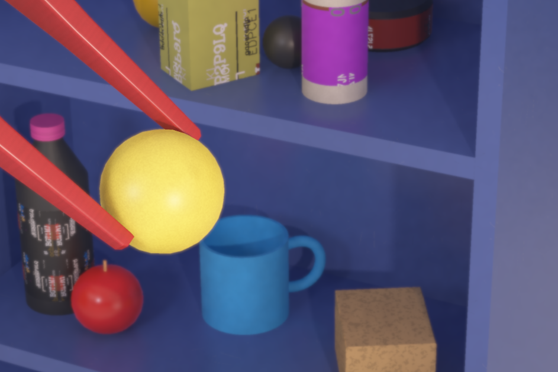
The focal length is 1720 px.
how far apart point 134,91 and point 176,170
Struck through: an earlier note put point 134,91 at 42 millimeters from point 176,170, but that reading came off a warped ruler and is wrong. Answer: From point 134,91 to point 176,170 it is 38 millimeters.
